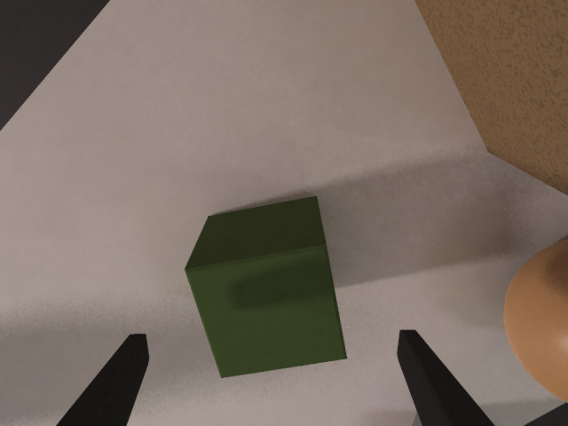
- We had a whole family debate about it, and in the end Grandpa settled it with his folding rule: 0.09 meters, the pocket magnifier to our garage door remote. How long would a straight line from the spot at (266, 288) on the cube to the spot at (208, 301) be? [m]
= 0.017
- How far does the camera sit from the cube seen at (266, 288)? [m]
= 0.118
